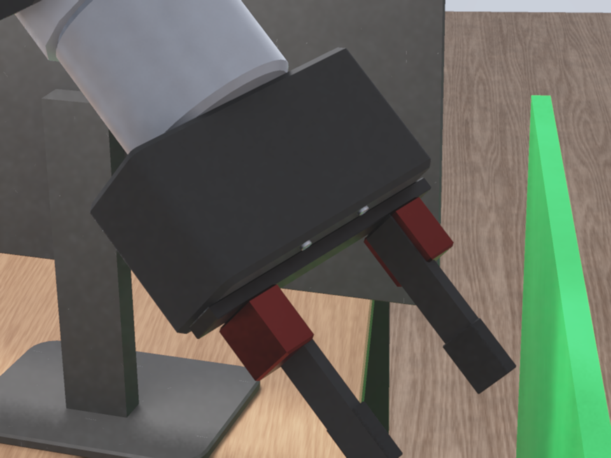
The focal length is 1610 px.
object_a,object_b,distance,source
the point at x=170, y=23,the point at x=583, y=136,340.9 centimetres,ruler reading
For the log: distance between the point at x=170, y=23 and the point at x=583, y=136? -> 340.9 centimetres
